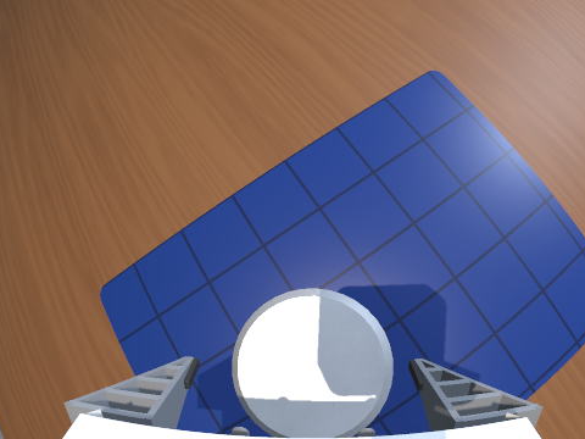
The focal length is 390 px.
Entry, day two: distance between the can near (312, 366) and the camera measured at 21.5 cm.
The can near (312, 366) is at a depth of 21.5 cm.
